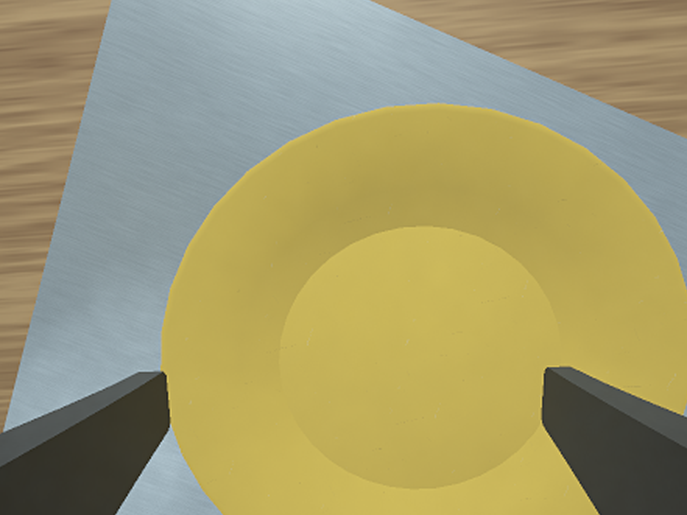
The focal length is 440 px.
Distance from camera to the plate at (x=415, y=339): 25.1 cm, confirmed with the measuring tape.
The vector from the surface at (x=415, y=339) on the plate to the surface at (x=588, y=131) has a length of 14.6 cm.
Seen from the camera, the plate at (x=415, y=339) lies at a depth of 25.1 cm.
